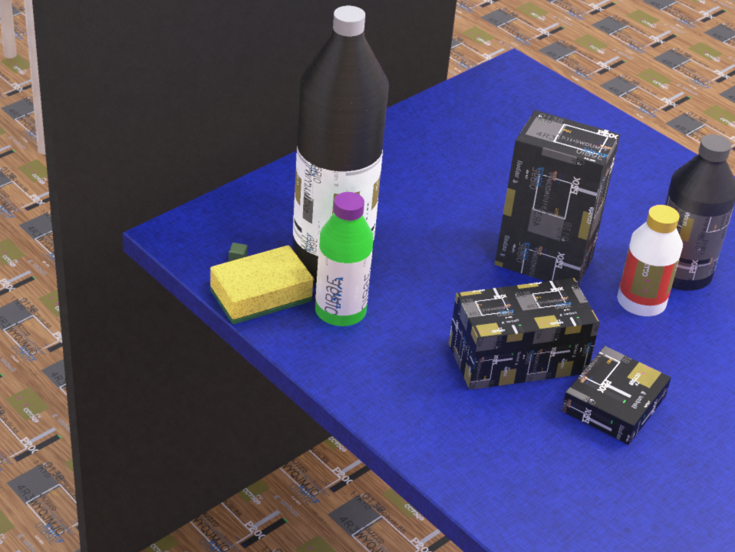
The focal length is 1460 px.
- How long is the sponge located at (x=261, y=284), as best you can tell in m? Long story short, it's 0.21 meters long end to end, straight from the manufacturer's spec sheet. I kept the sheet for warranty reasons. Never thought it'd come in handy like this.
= 0.21
